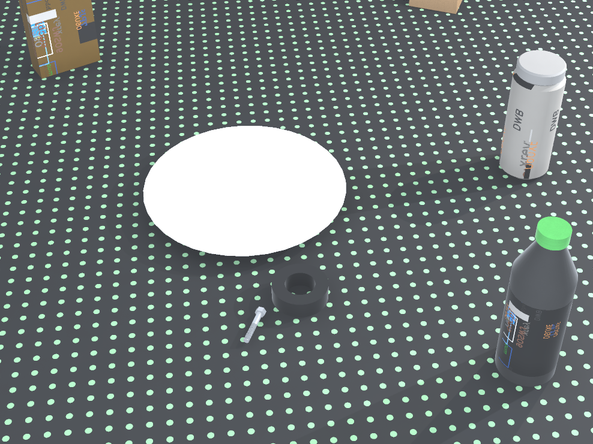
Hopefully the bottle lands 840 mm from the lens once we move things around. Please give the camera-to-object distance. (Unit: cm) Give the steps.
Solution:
True span: about 5.8 cm
Edge pixels: (507, 295), (571, 307)
Apparent span = sqrt((571 - 507)^2 + (307 - 295)^2) = 65 px
Focal length: about 980 px
Distance = focal length * true span / apparent span = 980 * 5.8 / 65 = 87.4 cm
